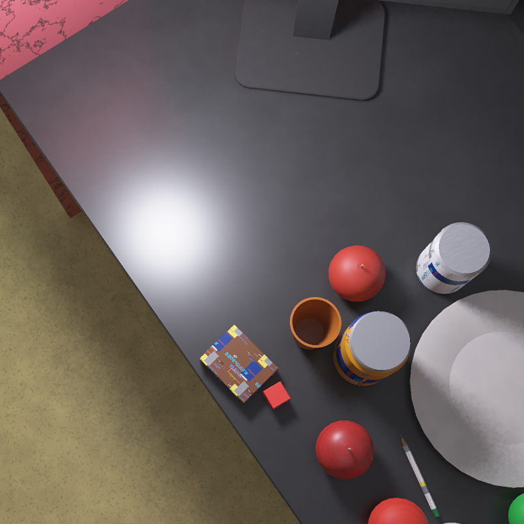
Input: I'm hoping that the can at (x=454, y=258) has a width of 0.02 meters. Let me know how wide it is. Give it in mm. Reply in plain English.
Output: About 69 mm.
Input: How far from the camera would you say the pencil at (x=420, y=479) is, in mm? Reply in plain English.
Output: Looks like 1042 mm.
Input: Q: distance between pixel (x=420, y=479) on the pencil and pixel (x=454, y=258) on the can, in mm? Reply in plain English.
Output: I'd say 299 mm.
